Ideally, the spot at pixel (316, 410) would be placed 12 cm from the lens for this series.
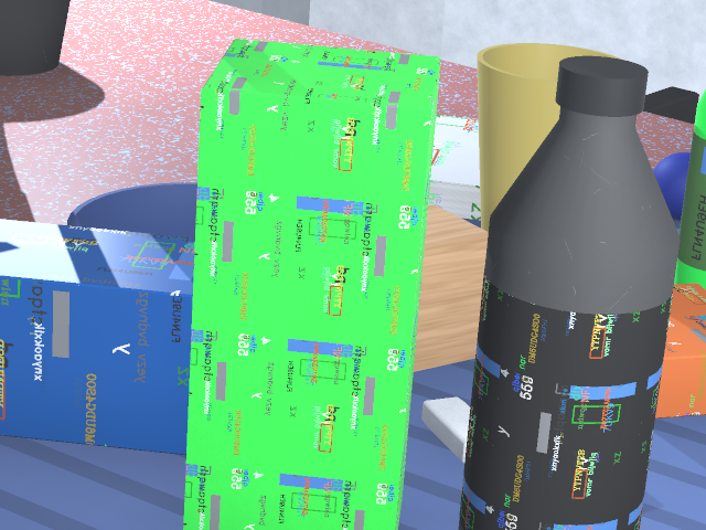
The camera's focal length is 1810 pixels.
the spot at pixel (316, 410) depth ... 62.3 cm.
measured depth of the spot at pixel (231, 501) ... 63.8 cm.
